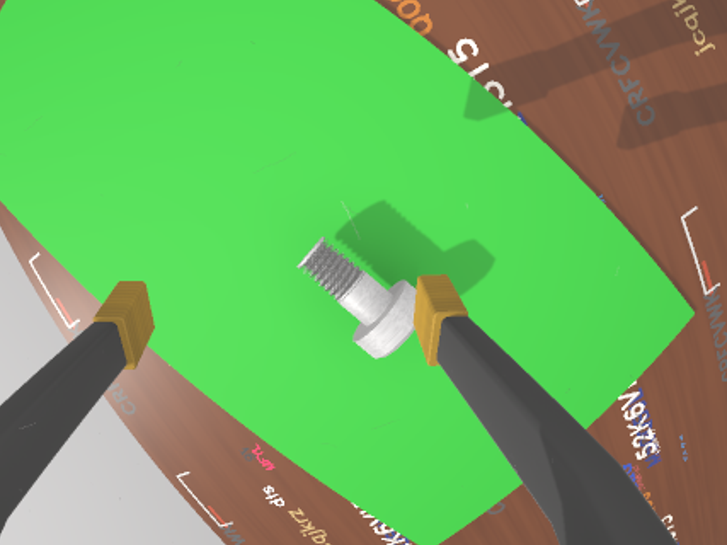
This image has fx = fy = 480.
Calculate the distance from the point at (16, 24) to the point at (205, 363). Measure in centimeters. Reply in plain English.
Roughly 24.9 cm.
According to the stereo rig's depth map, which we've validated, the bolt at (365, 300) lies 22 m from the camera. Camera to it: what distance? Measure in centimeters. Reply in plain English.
It looks closer to 21.7 cm, so I'd double-check that 22 m.
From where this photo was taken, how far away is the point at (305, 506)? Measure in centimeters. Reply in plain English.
That's 29.3 cm.
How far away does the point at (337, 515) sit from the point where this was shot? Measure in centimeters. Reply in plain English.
Looks like 29.3 cm.
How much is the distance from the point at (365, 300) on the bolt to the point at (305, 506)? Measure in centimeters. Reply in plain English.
Roughly 16.7 cm in a straight line.
